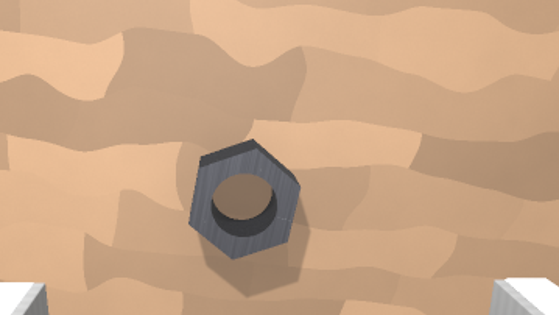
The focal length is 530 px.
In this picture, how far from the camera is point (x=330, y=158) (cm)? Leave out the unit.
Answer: 21.8
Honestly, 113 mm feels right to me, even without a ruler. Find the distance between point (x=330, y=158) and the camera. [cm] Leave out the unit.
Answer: 21.8
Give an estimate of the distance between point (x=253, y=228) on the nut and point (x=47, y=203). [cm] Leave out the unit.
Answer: 8.5
